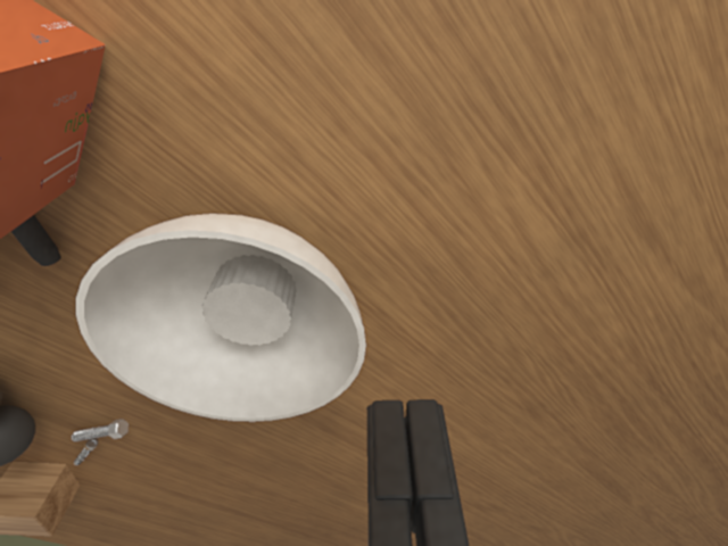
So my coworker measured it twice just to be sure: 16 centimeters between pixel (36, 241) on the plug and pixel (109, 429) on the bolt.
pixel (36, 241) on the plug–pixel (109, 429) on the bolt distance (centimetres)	16
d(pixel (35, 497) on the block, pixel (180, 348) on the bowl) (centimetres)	22.6
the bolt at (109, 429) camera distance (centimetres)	26
